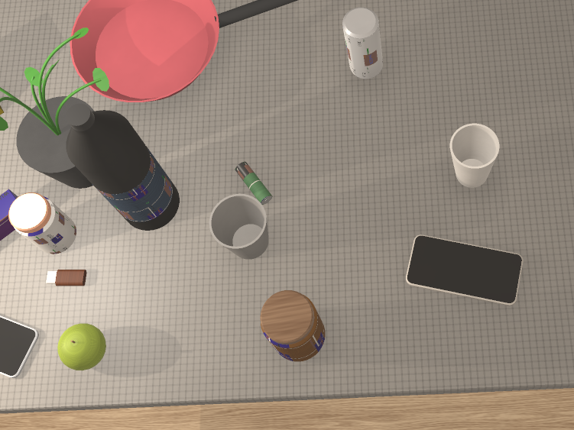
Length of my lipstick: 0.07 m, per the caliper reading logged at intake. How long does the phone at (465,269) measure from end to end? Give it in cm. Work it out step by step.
Depth ~ 131.6 cm
Endpoints: (410, 259), (519, 281)
Size in pixels = sqrt((519 - 410)**2 + (281 - 259)**2) = 111 px
Focal length ~ 920 px
Physical size = depth * size in pixels / focal length = 131.6 * 111 / 920 = 15.9 cm
